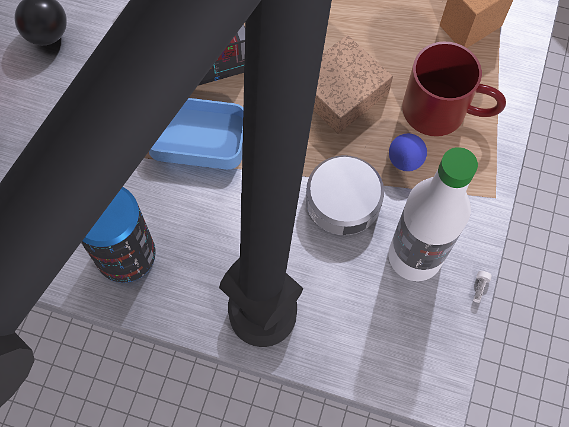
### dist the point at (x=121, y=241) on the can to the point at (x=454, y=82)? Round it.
44 centimeters

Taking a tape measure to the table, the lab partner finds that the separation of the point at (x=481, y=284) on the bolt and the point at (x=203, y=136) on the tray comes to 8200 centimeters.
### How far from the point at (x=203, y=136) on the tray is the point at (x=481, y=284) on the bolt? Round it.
It looks closer to 36 centimeters, so I'd double-check that 8200 centimeters.

